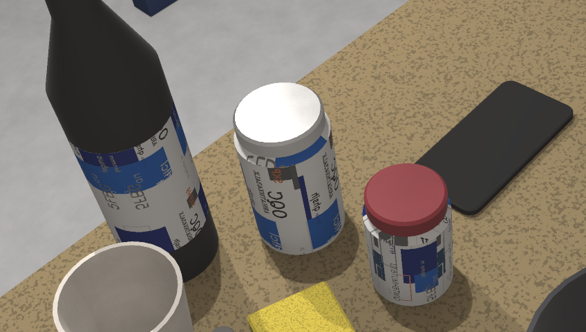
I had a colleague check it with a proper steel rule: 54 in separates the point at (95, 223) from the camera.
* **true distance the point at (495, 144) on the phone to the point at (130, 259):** 10.3 in
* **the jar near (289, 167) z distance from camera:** 19.4 in
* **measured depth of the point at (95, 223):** 54 in
